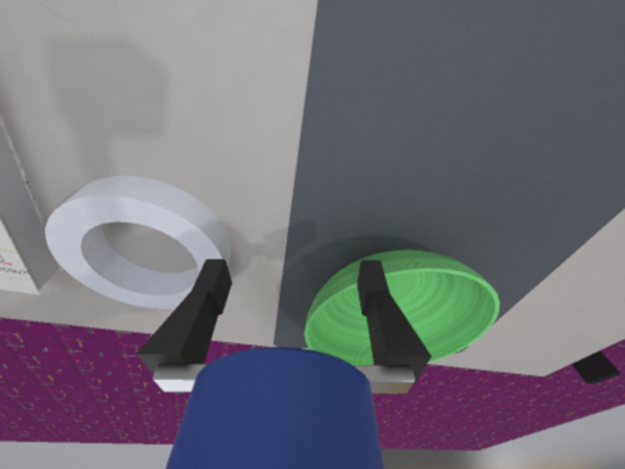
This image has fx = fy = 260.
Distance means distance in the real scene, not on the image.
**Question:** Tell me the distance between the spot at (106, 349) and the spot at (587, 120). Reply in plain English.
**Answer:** 2344 millimetres

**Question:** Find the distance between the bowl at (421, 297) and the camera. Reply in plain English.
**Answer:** Roughly 257 millimetres.

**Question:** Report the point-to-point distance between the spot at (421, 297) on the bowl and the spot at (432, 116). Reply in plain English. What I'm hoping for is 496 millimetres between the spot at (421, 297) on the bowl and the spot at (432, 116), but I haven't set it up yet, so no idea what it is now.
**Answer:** Around 173 millimetres, point to point.

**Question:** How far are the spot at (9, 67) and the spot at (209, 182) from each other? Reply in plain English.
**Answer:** About 104 millimetres, straight-line.

